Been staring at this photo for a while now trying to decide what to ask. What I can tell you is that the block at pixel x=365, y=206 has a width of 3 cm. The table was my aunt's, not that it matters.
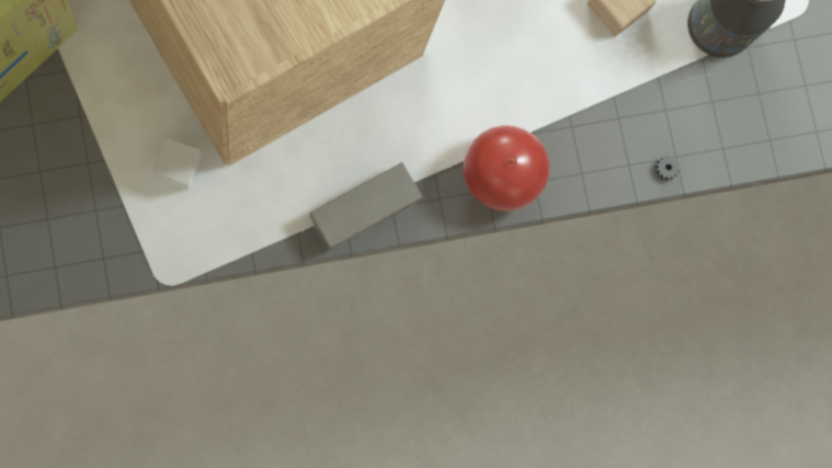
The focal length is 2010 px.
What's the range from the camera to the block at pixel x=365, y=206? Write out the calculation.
Real span ~ 3.0 cm (given)
Edge pixels: (355, 187), (375, 225)
Span in the image = sqrt((375 - 355)**2 + (225 - 187)**2) = 43 px
Depth = focal length * real span / span in the image = 2010 * 3.0 / 43 = 140.2 cm
